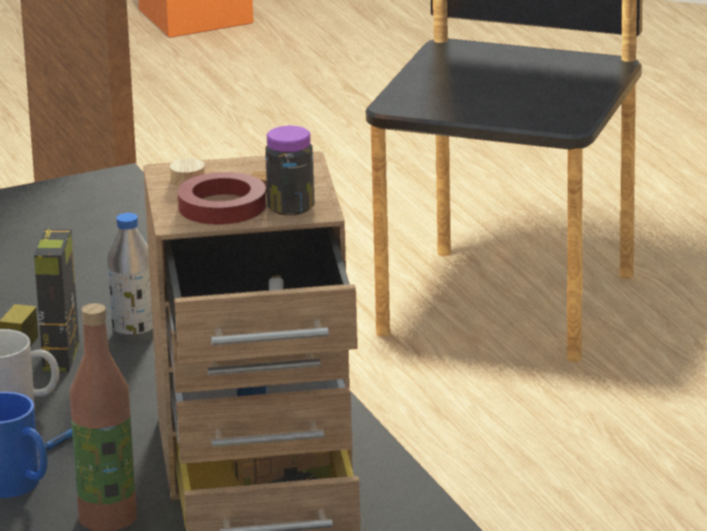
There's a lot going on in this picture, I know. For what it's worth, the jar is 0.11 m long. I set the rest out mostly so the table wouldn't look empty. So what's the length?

0.11 m

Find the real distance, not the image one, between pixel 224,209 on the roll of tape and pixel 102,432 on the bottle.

0.31 m

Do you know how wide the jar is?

0.06 m

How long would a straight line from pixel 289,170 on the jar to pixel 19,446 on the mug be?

0.51 m

